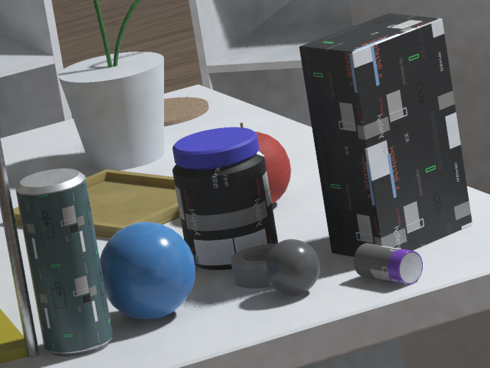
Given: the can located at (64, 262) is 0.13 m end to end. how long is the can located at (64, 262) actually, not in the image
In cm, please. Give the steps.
Actual size ≈ 13.0 cm, as given
No estimate is needed, so the answer is 13.0 cm.
